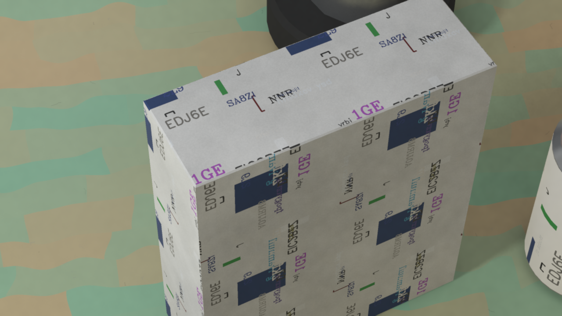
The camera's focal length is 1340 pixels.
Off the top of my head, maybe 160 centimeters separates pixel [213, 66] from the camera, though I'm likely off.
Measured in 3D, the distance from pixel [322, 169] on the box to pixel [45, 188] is 26.7 centimeters.
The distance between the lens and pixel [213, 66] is 92.7 centimeters.
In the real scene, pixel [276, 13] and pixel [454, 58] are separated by 26.8 centimeters, point to point.
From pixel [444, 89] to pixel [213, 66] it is 30 centimeters.
